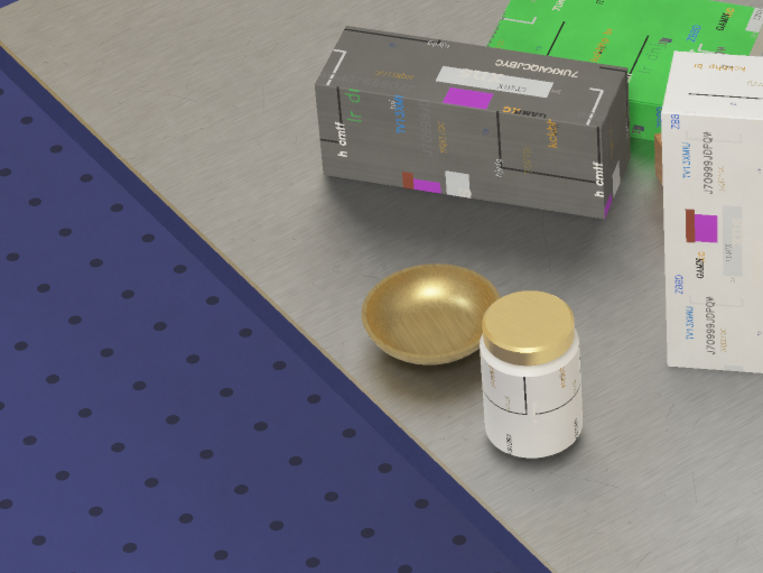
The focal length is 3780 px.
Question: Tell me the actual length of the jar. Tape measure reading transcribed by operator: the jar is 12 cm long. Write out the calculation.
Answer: Physical size ≈ 12.0 cm, as given
There's nothing to calculate: the length is 12.0 cm.
